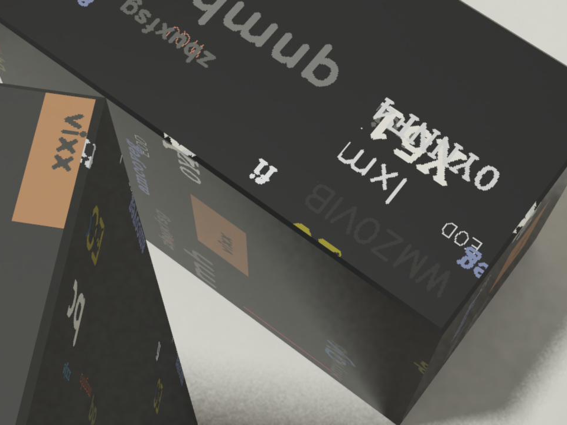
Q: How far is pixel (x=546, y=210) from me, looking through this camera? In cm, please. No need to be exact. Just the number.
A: 25
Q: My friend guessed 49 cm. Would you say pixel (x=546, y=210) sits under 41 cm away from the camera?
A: Yes
